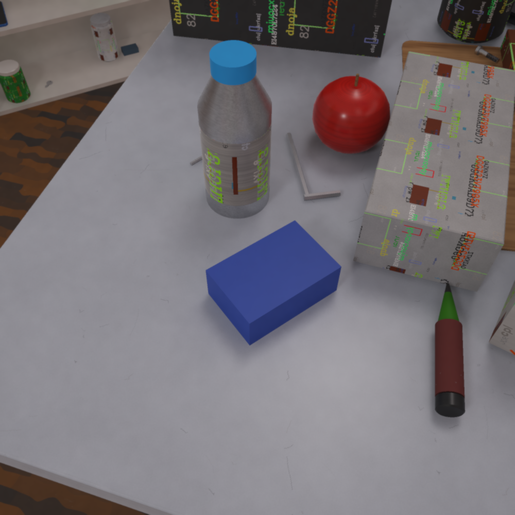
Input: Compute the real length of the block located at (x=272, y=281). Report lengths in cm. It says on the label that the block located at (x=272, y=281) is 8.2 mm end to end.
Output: Roughly 8.2 centimeters. The 8.2 mm figure must have the wrong number or unit.
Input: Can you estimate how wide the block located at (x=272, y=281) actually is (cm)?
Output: 5.8 centimeters.
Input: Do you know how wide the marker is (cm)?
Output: 1.7 centimeters.
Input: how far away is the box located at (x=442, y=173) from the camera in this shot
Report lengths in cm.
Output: 39.7 centimeters.
